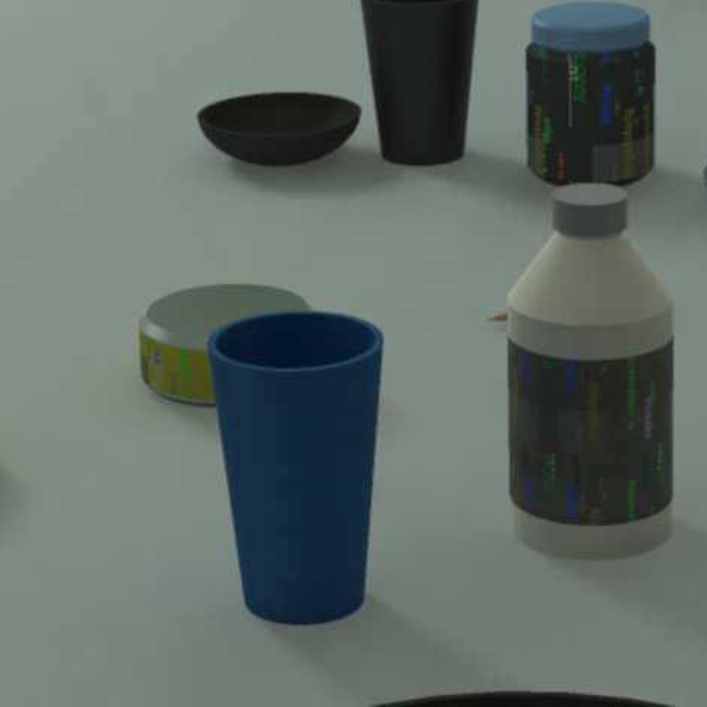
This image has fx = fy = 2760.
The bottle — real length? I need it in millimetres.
151
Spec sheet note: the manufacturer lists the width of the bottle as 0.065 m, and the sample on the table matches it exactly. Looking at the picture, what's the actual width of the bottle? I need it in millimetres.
65
